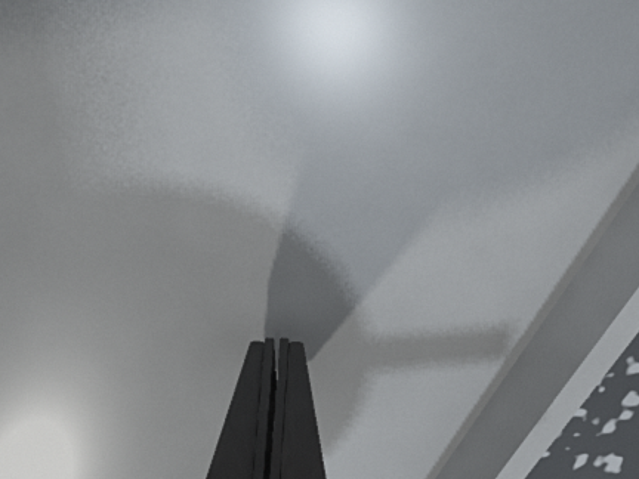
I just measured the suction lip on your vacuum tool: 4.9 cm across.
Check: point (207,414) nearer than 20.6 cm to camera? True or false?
True
